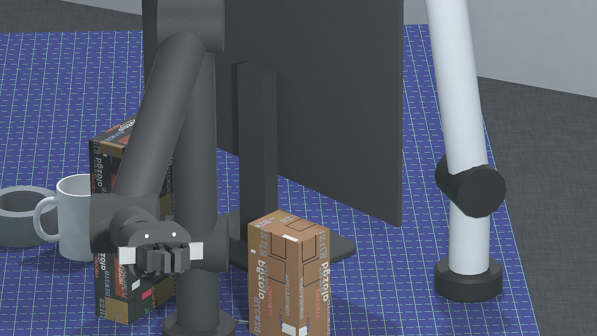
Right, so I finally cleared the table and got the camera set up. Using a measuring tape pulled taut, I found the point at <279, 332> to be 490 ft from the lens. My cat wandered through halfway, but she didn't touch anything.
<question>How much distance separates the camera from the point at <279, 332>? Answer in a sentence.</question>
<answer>About 12.3 ft, going by the photo. Is 490 ft a typo?</answer>
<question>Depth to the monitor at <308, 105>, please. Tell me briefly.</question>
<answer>About 12.7 ft.</answer>
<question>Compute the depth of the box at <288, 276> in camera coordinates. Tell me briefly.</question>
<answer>Somewhere near 12.1 ft.</answer>
